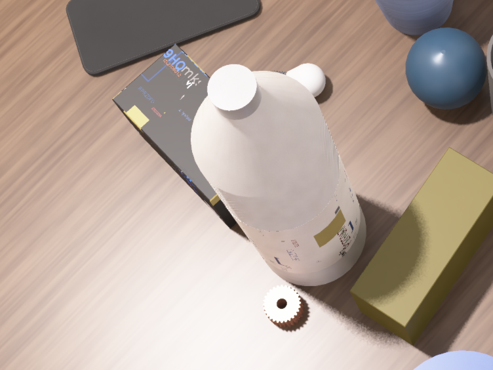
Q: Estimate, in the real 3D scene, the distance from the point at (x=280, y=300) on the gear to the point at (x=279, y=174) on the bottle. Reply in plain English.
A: Estimated: 23.4 centimeters.
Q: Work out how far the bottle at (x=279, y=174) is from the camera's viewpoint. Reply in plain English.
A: Around 87.3 centimeters.
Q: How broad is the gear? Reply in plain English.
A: Around 2.9 centimeters across.
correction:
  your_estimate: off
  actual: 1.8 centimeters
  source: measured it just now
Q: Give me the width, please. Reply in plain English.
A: 1.8 centimeters
